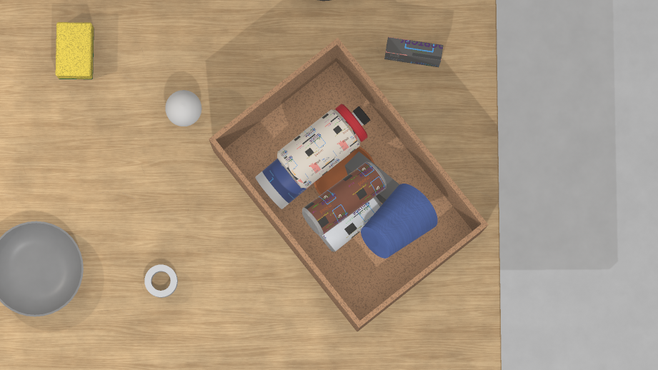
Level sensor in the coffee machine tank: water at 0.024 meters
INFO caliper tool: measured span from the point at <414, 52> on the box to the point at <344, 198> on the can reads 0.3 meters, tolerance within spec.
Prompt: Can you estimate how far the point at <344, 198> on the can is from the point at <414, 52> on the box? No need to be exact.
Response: 0.3 meters

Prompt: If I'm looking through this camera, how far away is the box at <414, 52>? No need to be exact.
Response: 3.7 meters

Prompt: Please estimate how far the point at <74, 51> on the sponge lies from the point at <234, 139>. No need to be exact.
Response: 0.3 meters

